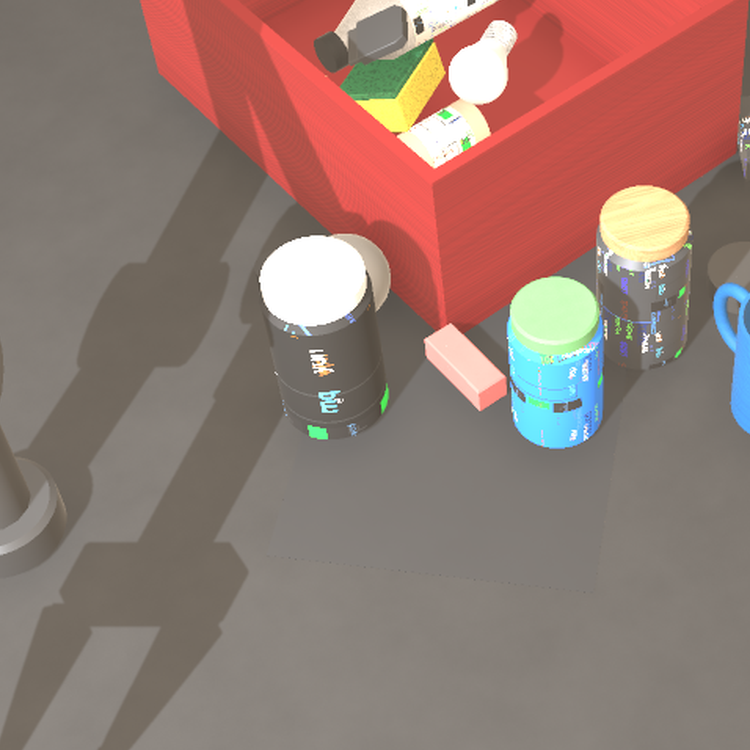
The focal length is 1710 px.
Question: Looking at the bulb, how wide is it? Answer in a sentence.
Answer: Edge to edge, the bulb spans 0.041 m.

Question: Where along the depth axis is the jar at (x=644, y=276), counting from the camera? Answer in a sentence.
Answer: The distance from the camera to the jar at (x=644, y=276) is 1.172 m.

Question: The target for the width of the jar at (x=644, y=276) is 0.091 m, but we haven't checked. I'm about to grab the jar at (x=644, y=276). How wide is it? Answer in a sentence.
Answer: The true width of the jar at (x=644, y=276) is 0.064 m.

